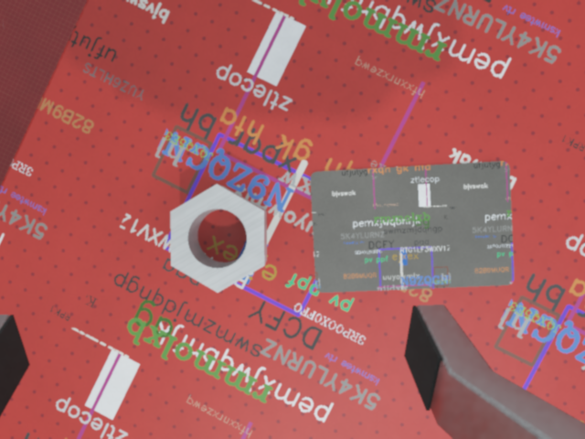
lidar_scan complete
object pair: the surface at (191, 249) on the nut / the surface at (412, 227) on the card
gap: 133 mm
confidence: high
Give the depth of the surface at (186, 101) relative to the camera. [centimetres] 28.5 centimeters
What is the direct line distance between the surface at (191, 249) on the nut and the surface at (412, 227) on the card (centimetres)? 13.3 centimeters
